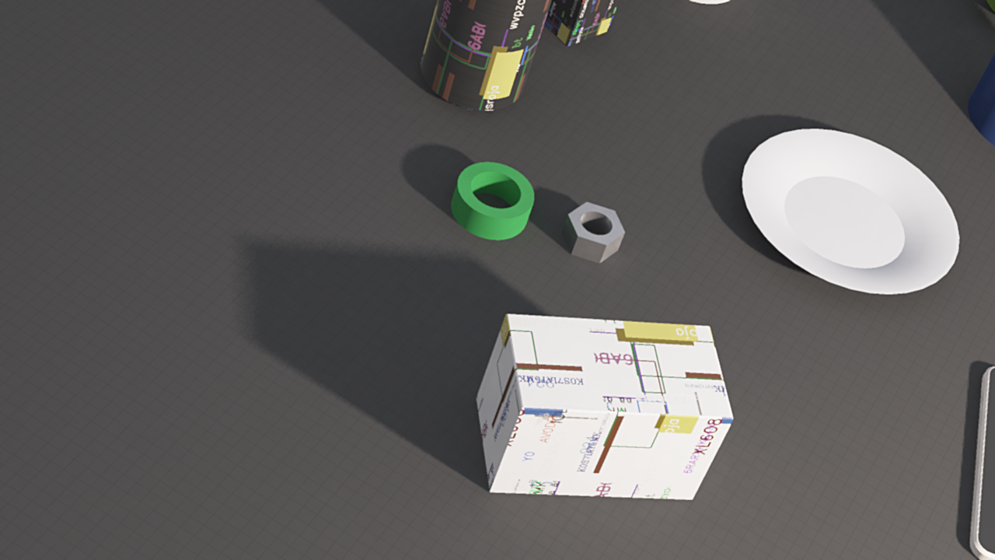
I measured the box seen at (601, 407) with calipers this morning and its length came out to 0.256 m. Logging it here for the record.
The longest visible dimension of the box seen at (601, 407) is 0.256 m.
